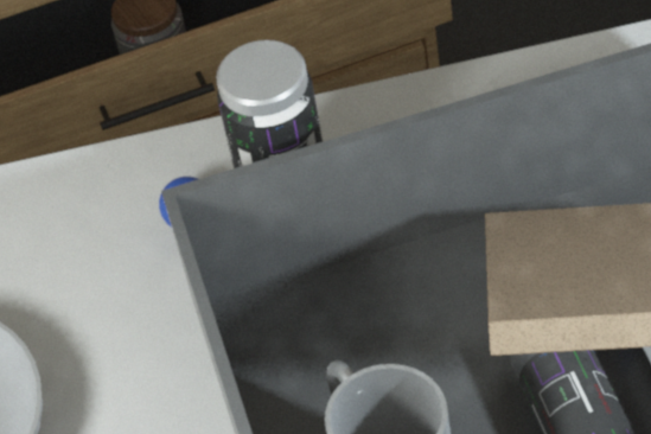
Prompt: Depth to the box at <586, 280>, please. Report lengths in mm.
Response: 1070 mm.

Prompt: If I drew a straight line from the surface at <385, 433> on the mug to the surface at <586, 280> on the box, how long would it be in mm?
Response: 170 mm.

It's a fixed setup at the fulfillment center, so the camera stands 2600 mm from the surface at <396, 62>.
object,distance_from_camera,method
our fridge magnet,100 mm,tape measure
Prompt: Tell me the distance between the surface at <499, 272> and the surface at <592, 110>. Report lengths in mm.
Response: 196 mm.

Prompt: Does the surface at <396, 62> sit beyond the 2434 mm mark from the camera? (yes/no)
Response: Yes.

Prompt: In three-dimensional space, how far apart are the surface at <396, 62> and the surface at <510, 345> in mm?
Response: 1581 mm.

